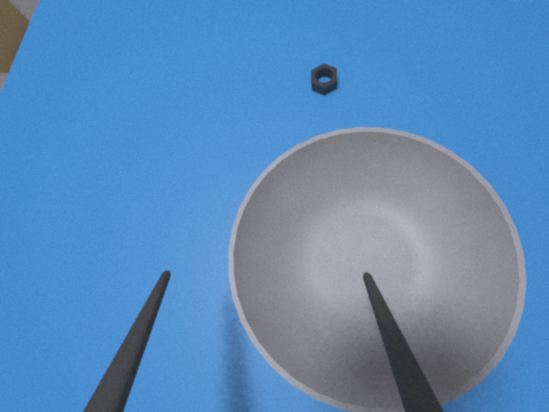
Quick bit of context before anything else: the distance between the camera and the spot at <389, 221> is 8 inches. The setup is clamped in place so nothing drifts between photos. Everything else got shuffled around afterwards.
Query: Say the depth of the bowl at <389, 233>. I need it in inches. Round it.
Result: Approximately 8 inches
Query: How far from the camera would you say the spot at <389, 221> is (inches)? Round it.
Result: 8 inches
